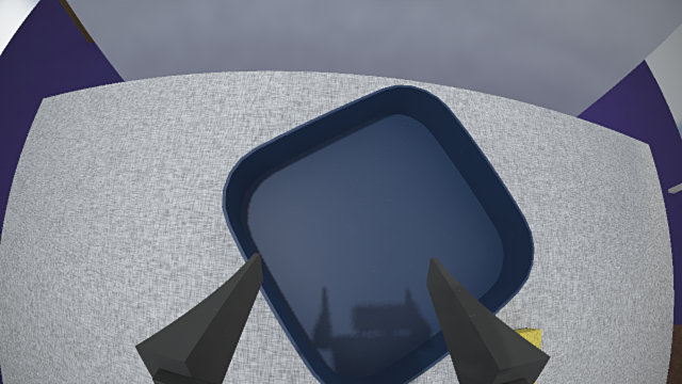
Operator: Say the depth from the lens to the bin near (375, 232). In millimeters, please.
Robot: 353
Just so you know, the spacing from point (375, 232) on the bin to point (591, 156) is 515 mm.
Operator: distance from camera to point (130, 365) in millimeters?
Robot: 267
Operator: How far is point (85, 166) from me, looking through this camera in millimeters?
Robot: 349
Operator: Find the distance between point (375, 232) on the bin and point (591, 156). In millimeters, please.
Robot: 515
